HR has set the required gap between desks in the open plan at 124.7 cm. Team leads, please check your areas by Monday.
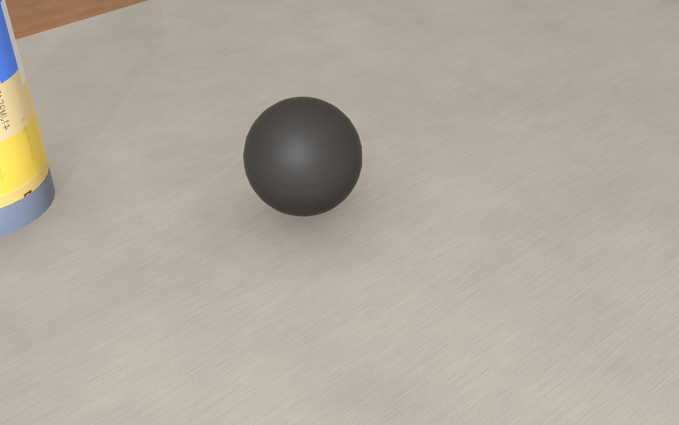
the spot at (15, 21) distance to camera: 242.2 cm
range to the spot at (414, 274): 36.6 cm
